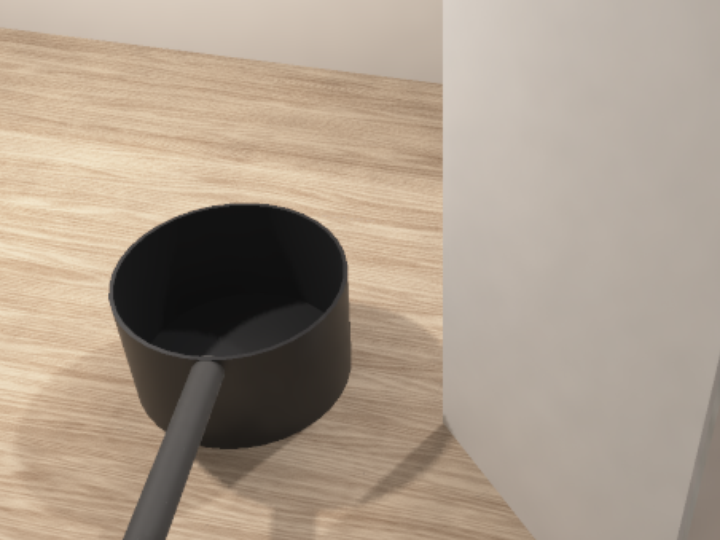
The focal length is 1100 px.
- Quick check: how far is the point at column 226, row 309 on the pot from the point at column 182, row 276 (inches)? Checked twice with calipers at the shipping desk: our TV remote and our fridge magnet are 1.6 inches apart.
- 1.9 inches
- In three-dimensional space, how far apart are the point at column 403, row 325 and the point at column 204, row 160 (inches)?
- 11.9 inches
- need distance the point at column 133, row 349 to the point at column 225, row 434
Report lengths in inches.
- 3.5 inches
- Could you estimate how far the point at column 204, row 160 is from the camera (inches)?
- 42.6 inches
